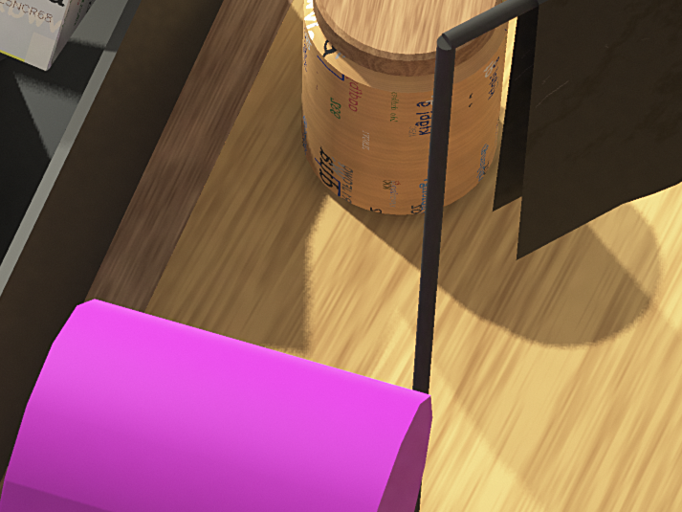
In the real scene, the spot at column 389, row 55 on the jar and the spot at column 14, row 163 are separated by 8 in, point to point.
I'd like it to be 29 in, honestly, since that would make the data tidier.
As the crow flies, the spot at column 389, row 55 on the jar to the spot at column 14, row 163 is 8 in.
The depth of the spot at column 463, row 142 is 62 in.
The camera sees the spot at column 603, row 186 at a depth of 52 in.
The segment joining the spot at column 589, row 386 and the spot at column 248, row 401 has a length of 20 in.
